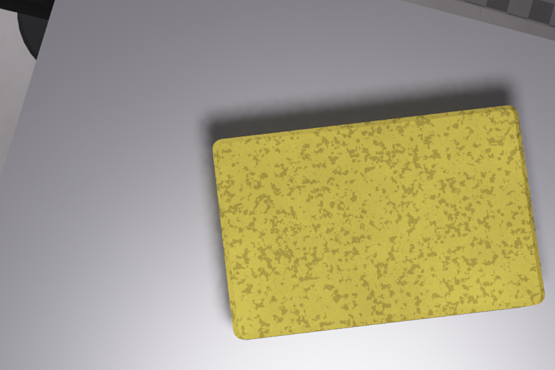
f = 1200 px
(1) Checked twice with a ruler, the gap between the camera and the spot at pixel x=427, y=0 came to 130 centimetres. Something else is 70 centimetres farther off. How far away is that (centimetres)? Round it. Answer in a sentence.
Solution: That would be 200 centimetres.
